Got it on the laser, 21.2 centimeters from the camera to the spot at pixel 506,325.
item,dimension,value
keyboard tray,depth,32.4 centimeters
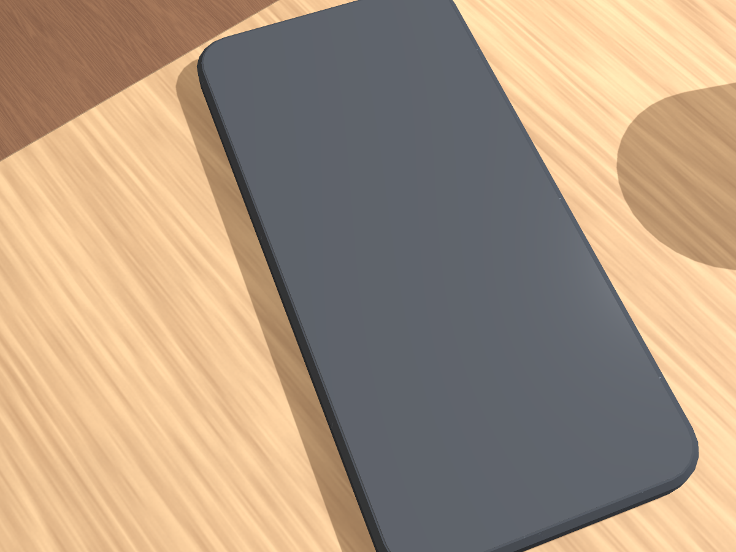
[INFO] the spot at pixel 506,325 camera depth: 21.2 centimeters
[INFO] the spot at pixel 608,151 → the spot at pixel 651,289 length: 3.9 centimeters
